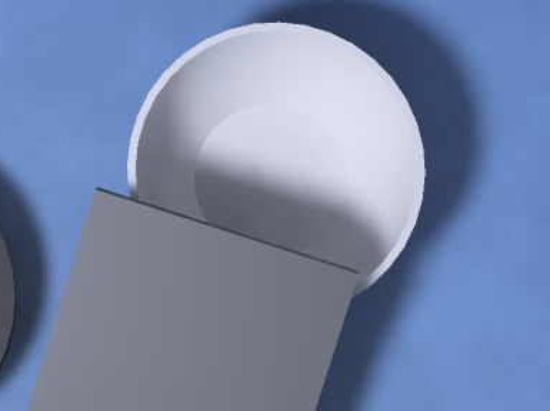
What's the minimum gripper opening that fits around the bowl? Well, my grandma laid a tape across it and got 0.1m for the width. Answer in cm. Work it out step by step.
Real size ≈ 10.0 cm (from the question)
So the width is 10.0 cm.
